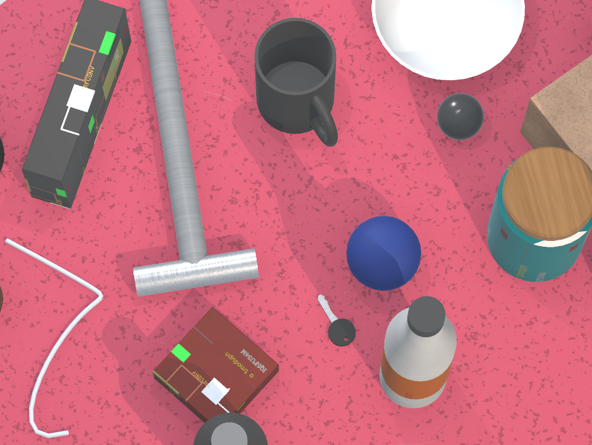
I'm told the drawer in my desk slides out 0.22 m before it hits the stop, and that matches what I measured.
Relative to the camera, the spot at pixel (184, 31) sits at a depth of 2.25 m.
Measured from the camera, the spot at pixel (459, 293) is 2.18 m away.
